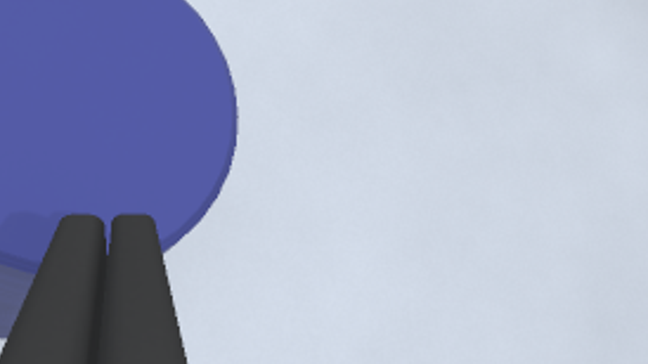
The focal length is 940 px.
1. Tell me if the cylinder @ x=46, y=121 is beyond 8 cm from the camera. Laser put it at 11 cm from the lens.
Yes.
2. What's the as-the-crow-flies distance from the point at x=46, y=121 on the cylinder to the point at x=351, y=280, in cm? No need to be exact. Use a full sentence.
The vector from the point at x=46, y=121 on the cylinder to the point at x=351, y=280 has a length of 9 cm.
